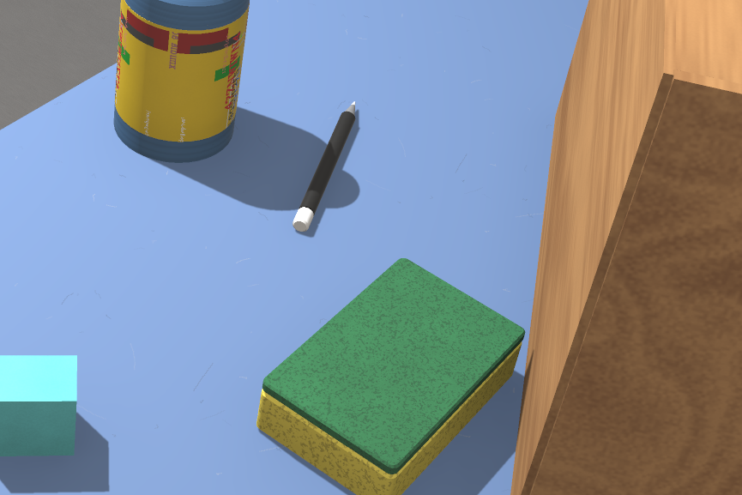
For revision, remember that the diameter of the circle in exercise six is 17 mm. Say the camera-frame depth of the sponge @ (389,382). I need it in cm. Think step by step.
True size: about 7.9 cm
Edge pixels: (329, 320), (454, 437)
Size in pixels = sqrt((454 - 329)^2 + (437 - 320)^2) = 171 px
Focal length: about 1530 px
Depth = focal length * true size / size in pixels = 1530 * 7.9 / 171 = 70.7 cm
